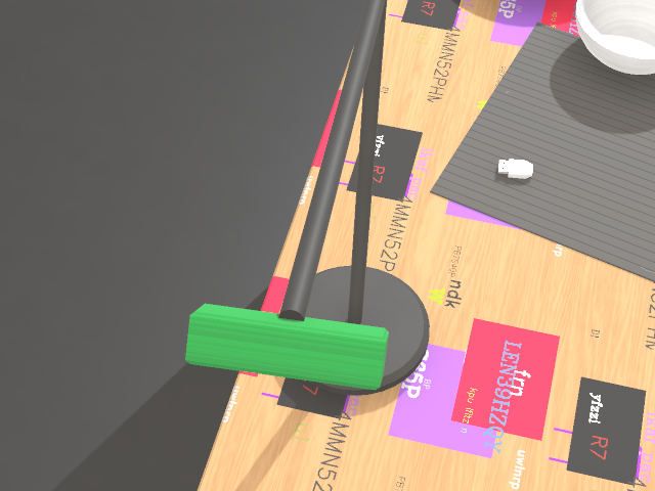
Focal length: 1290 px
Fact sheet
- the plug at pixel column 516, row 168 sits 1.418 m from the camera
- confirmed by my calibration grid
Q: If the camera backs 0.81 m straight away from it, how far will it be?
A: 2.228 m
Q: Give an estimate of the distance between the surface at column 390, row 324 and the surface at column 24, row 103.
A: approx. 1.525 m
